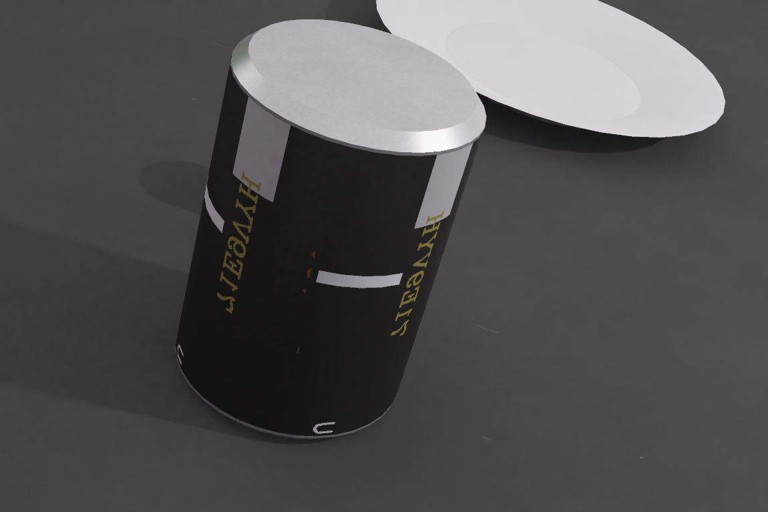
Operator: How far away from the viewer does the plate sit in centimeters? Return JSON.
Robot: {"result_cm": 68.2}
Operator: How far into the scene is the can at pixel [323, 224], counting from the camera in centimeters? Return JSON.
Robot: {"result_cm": 32.7}
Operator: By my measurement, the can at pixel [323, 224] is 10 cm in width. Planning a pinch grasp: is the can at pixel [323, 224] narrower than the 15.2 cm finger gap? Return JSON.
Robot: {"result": true}
